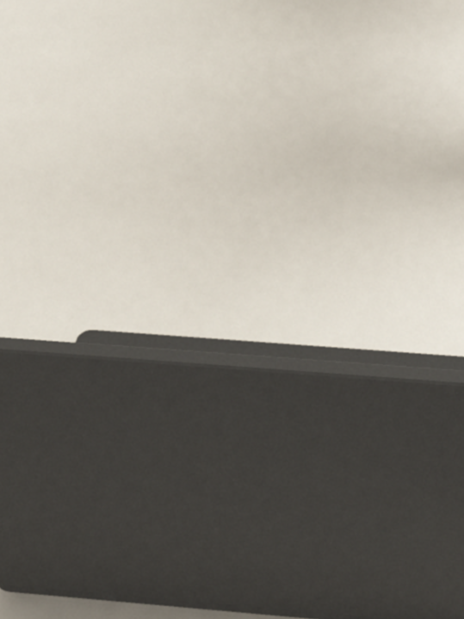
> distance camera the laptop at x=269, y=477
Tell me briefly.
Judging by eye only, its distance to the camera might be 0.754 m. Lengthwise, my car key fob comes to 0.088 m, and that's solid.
The laptop at x=269, y=477 sits about 0.846 m away.
